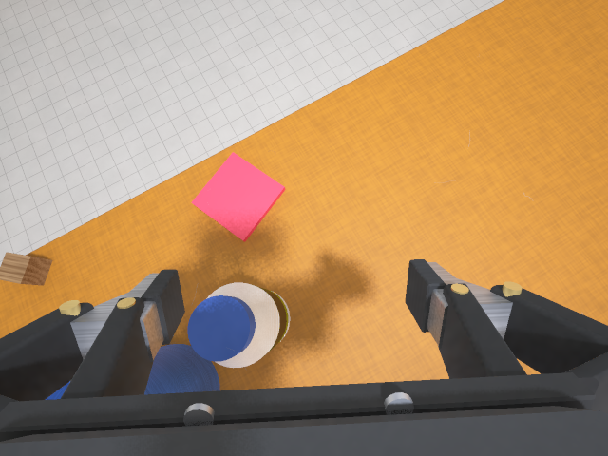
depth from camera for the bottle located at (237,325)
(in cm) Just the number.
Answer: 15.3
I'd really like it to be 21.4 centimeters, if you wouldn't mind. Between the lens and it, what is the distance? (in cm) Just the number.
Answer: 15.3
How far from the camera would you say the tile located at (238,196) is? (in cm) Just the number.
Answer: 28
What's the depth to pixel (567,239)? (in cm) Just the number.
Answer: 26.3
